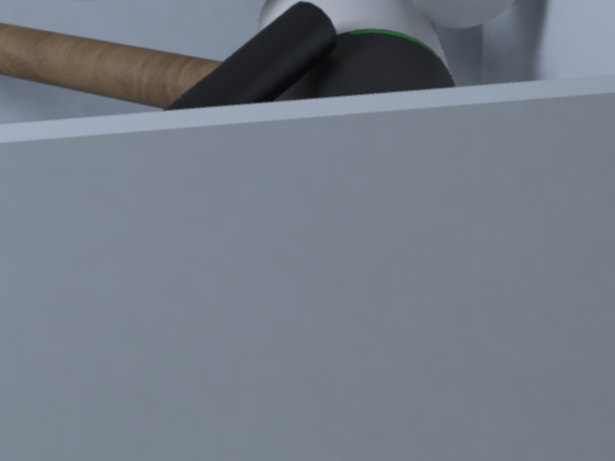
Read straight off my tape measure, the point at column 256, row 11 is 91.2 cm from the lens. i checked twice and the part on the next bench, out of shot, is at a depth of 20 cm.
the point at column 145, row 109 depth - 93.5 cm
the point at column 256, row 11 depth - 91.2 cm
